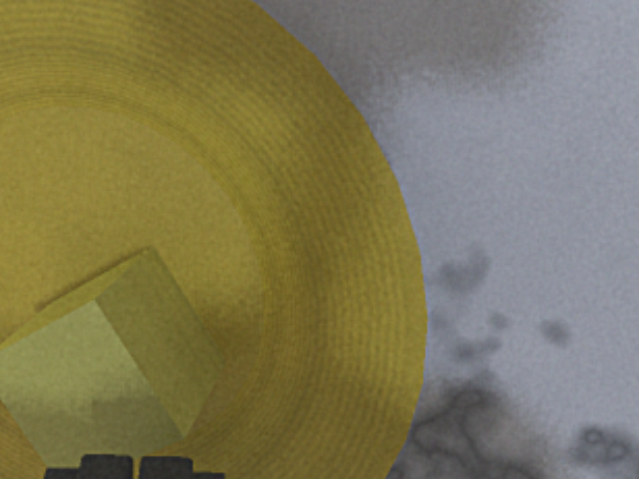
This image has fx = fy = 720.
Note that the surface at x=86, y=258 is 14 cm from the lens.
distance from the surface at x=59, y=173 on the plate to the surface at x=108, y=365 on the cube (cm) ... 4.3
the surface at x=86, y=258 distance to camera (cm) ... 14
